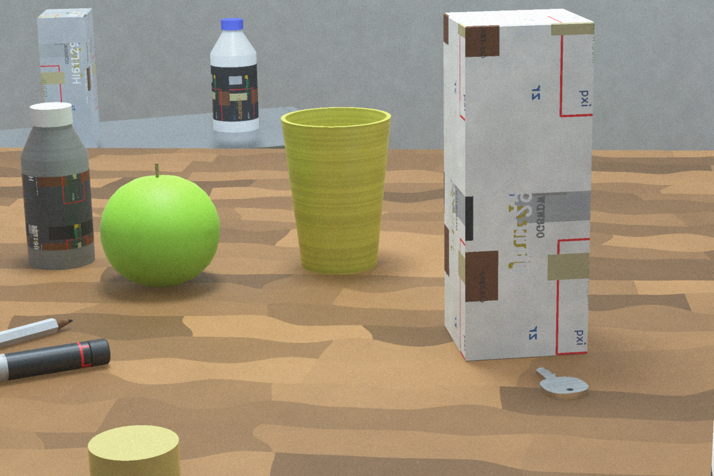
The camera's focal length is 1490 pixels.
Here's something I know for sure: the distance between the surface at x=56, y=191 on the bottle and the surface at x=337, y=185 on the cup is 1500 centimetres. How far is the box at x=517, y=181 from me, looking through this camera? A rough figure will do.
86 centimetres
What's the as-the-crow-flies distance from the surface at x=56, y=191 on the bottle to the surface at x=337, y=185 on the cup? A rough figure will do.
I think there's been a mix-up: it looks like 21 centimetres, not 1500 centimetres.
